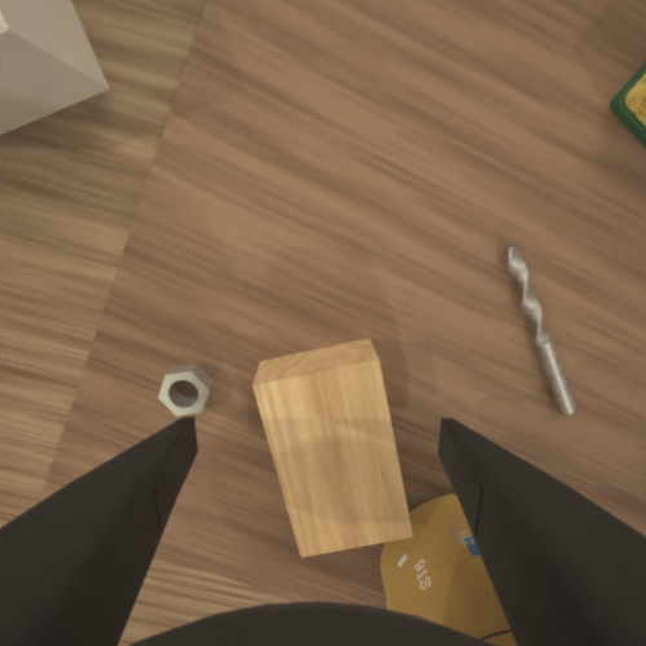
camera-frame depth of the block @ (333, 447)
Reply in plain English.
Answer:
It's 5.6 inches away.
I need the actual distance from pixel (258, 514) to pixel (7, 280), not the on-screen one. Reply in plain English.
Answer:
It comes to 5.1 inches.
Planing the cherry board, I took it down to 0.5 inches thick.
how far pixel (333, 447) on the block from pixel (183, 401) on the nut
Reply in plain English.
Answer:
Roughly 2.3 inches.
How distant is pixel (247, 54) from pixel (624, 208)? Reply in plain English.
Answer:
Close to 5.2 inches.
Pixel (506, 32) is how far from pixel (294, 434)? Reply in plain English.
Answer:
It's about 5.5 inches.
